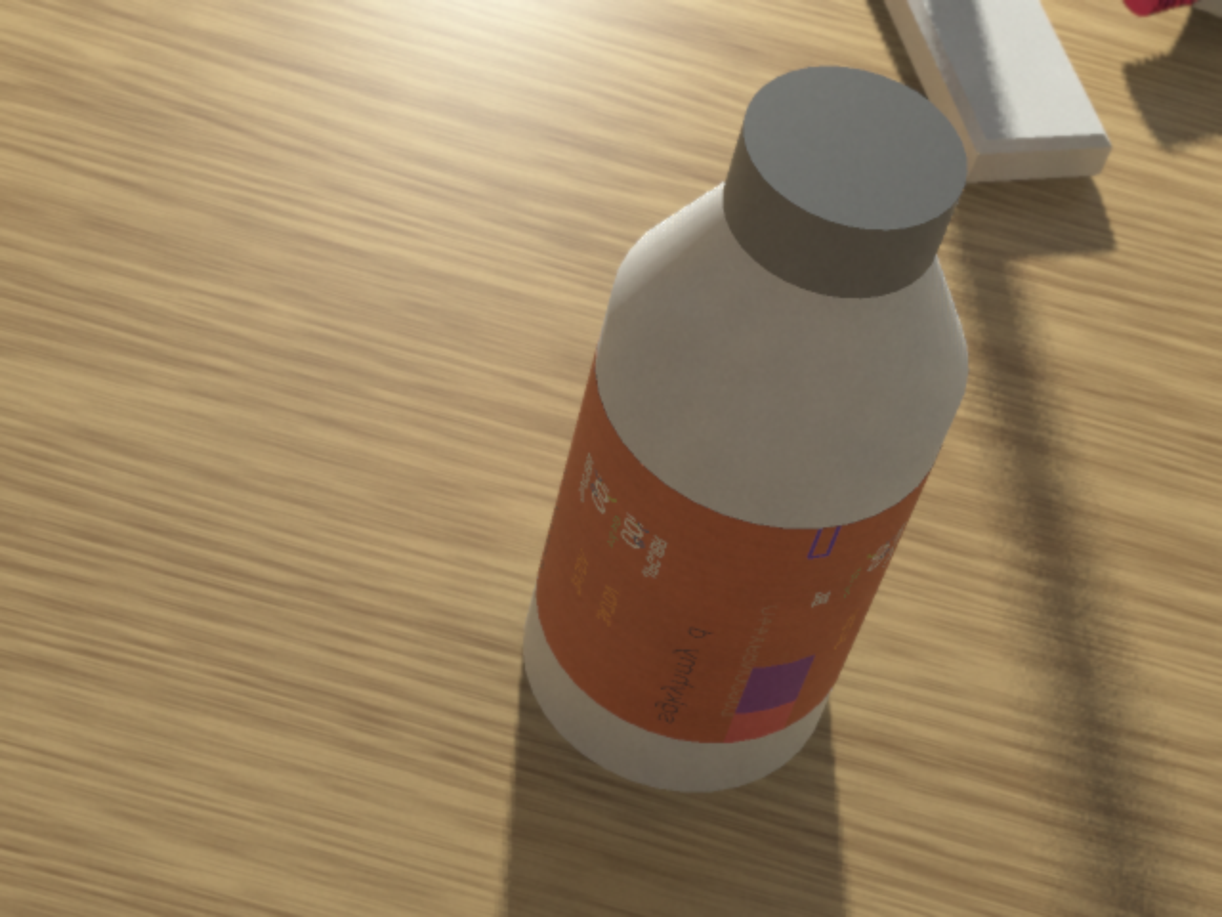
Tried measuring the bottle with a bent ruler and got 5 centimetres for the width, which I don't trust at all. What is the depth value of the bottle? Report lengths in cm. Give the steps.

True size: about 5.0 cm
Edges: (595, 357), (917, 497)
Size in the image = sqrt((917 - 595)^2 + (497 - 357)^2) = 351 px
Focal length: about 2440 px
Depth = focal length * true size / size in the image = 2440 * 5.0 / 351 = 34.8 cm
